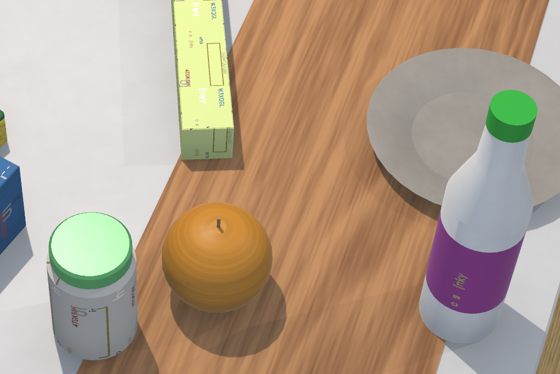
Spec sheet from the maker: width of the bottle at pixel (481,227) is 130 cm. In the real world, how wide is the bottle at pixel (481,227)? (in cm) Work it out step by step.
130 cm can't be right, so I'll go by the picture.
Depth ≈ 104.4 cm
Edge pixels: (441, 205), (527, 227)
Span in the image = √((527 − 441)² + (227 − 205)²) = 89 px
Focal length ≈ 1540 px
Physical span = depth × span in the image ÷ focal length = 104.4 × 89 ÷ 1540 = 6.0 cm
